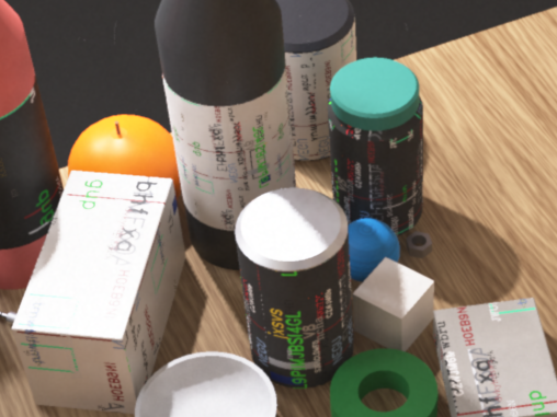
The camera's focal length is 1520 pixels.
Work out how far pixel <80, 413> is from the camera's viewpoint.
I'd estimate 38 inches.
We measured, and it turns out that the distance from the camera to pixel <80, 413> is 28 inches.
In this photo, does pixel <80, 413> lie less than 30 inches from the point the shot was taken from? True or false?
True.
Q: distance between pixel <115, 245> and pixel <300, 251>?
Straight line: 4 inches.
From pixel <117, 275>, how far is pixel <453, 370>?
It comes to 6 inches.
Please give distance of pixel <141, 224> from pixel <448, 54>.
It comes to 10 inches.
